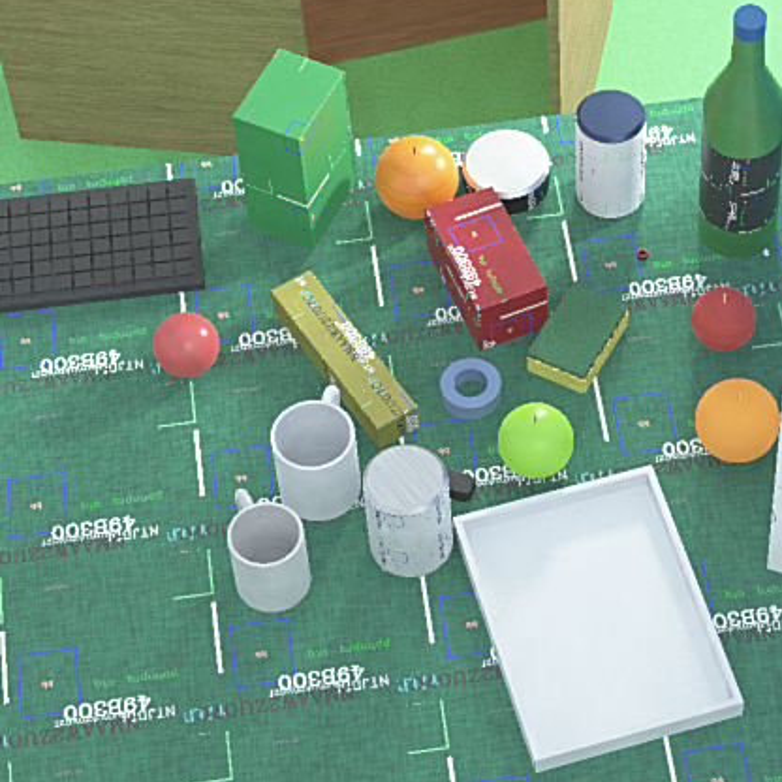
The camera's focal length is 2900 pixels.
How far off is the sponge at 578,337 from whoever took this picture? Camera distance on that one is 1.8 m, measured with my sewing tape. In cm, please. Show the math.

Distance from the camera ≈ 180.0 cm (from the question)
No estimate is needed, so the answer is 180.0 cm.
